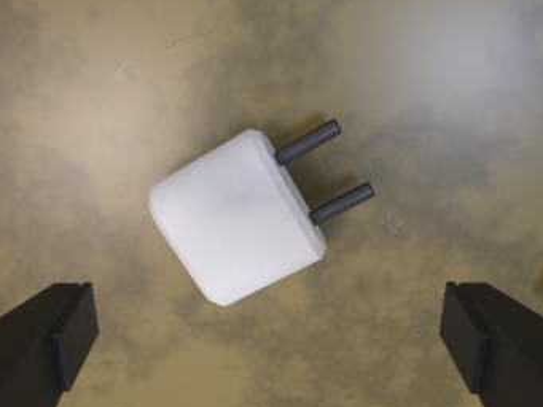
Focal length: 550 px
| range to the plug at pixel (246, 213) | 14 cm. |
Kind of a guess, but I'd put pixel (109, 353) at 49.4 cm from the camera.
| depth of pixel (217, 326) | 17.2 cm. |
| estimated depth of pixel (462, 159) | 15.4 cm. |
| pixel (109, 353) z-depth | 17.7 cm. |
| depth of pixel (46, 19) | 14.6 cm. |
